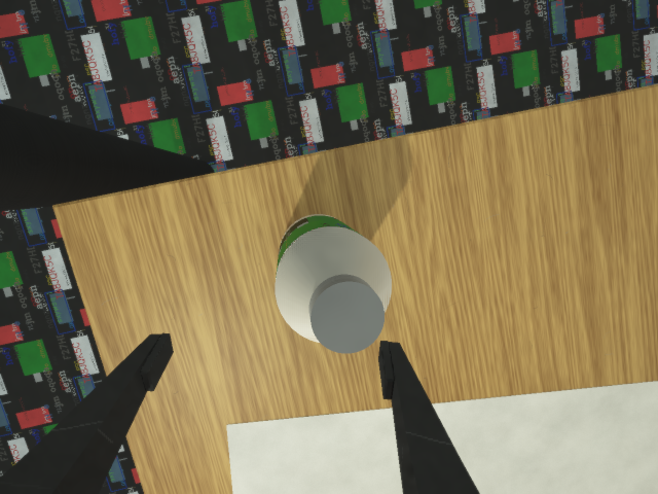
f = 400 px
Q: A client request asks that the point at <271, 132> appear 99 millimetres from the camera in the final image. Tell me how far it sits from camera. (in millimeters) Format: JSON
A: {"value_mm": 1132}
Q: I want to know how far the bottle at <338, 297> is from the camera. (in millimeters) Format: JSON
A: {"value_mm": 160}
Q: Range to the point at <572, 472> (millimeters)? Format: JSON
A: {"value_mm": 370}
